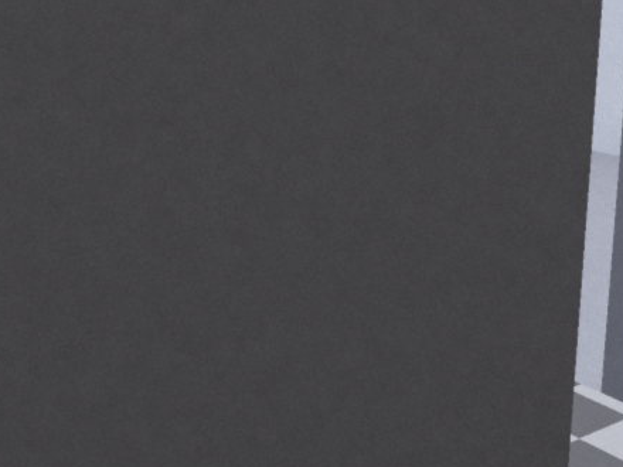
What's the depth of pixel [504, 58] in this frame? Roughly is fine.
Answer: Pixel [504, 58] sits 16 inches from the camera.
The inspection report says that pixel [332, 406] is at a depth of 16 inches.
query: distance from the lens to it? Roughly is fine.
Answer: Measured from the camera, pixel [332, 406] is 16 inches away.
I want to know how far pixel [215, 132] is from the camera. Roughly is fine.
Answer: Relative to the camera, pixel [215, 132] sits at a depth of 14 inches.
